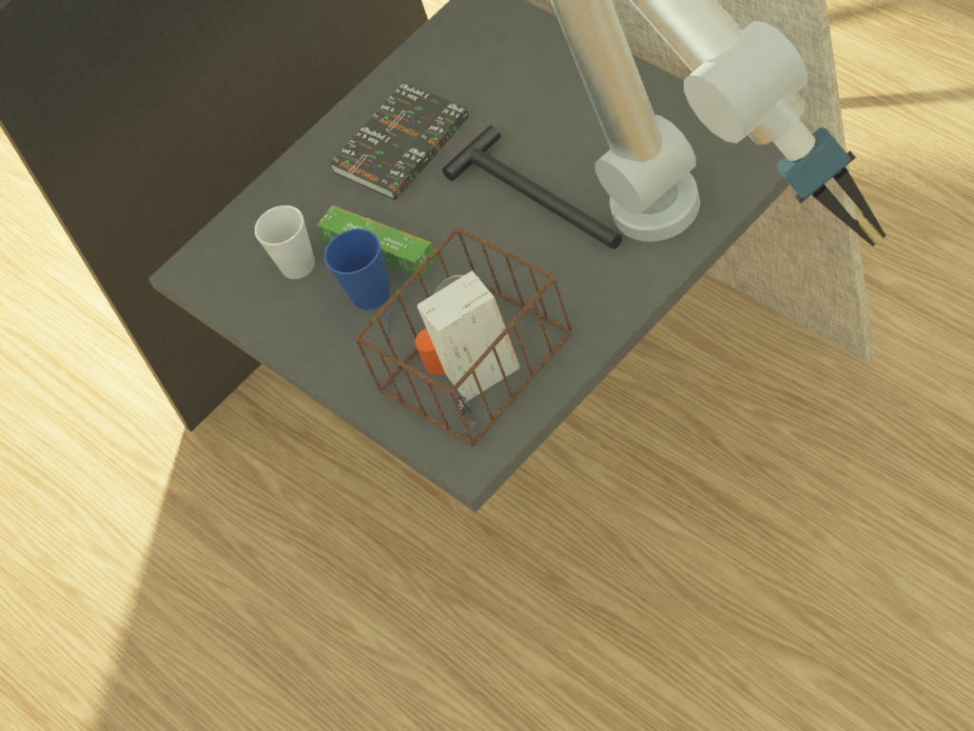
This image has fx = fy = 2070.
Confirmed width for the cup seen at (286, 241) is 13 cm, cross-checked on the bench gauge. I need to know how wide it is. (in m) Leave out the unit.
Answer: 0.13
